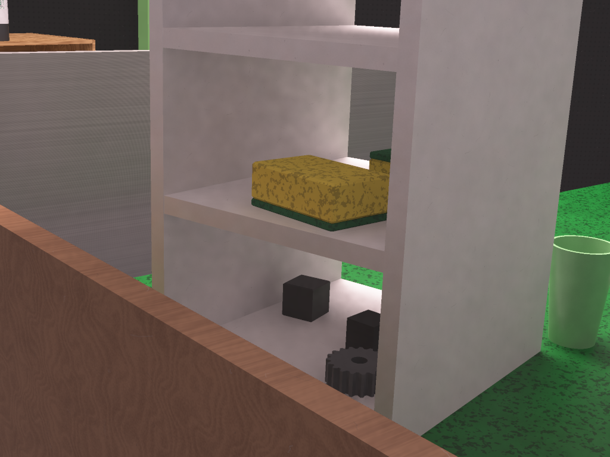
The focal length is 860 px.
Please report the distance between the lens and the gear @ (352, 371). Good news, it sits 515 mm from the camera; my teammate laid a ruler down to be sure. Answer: 515 mm
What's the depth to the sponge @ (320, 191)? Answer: 482 mm
